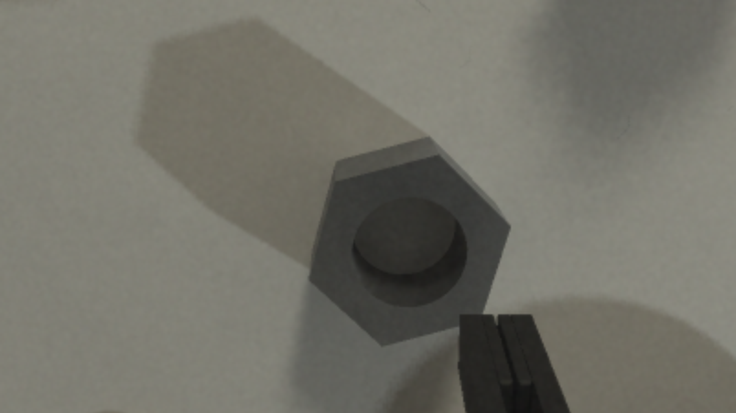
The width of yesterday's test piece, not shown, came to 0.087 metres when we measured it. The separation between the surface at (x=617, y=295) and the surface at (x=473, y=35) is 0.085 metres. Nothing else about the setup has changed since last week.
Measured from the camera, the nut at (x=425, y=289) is 0.218 metres away.
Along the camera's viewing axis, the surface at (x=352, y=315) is 0.209 metres out.
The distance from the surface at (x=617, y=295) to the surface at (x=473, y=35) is 0.085 metres.
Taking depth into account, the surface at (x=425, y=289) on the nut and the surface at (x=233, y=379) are 0.063 metres apart.
